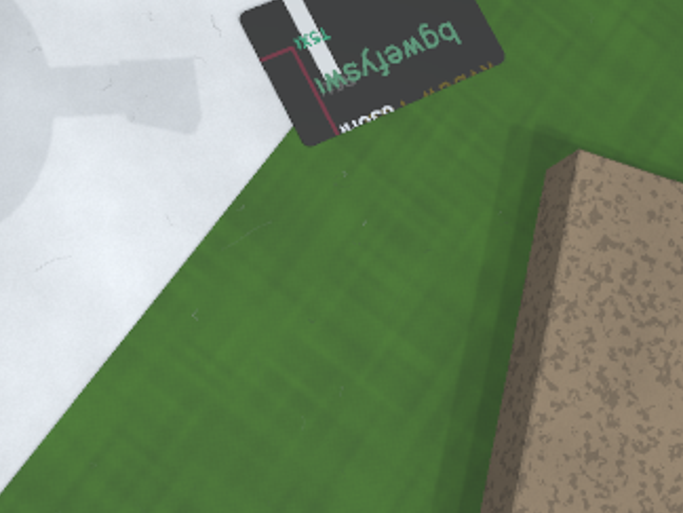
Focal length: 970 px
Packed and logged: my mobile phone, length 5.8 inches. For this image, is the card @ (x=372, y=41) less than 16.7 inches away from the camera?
yes
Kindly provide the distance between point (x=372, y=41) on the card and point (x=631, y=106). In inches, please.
My estimate is 4 inches.
